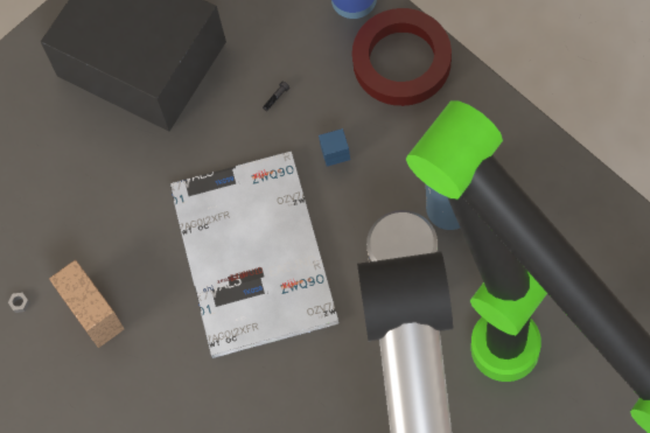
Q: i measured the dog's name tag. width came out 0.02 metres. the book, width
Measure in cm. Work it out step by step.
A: Depth ≈ 181.6 cm
Opposite edges: (192, 270), (314, 237)
Size in the image = √((314 - 192)² + (270 - 237)²) = 126 px
Focal length ≈ 1640 px
Real size = depth × size in the image / focal length = 181.6 × 126 / 1640 = 14.0 cm
